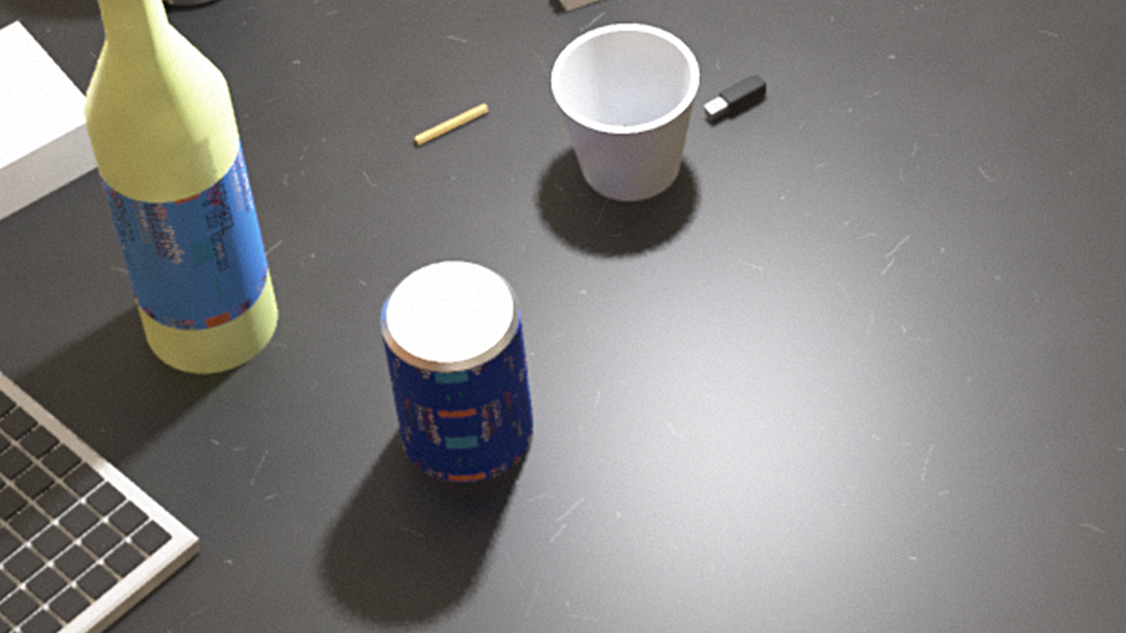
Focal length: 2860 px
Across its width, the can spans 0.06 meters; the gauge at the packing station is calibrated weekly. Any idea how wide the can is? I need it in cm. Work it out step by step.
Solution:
Physical span = 6.0 cm (from the question)
No estimate is needed, so the answer is 6.0 cm.
